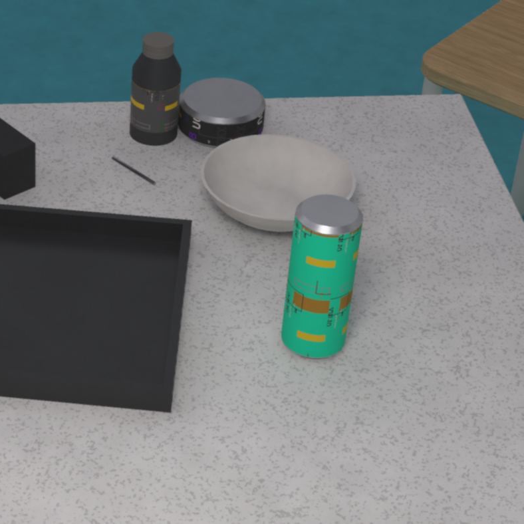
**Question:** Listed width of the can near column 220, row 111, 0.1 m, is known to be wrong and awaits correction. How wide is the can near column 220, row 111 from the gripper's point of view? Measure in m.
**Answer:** approximately 0.08 m

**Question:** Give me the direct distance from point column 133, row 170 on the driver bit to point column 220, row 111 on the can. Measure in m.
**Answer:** approximately 0.11 m

